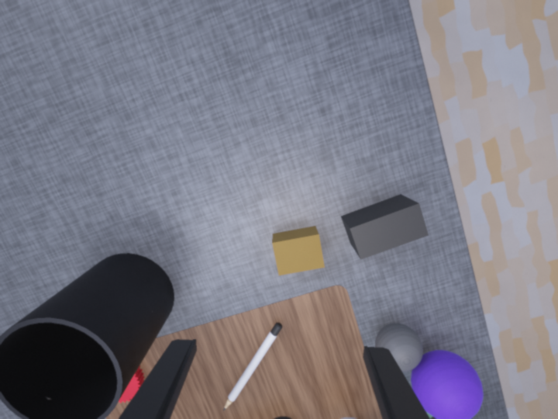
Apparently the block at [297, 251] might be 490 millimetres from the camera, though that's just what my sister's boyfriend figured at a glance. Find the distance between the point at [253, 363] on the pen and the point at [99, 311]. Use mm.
157
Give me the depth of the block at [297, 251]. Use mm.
268
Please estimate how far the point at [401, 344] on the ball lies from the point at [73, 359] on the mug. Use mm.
262
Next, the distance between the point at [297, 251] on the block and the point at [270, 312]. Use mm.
77
